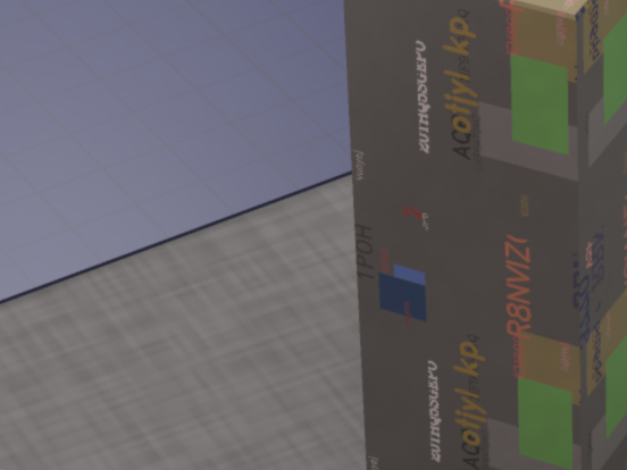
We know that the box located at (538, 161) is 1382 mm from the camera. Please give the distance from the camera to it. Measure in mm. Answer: 1382
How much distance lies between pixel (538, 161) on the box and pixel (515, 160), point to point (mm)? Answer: 9
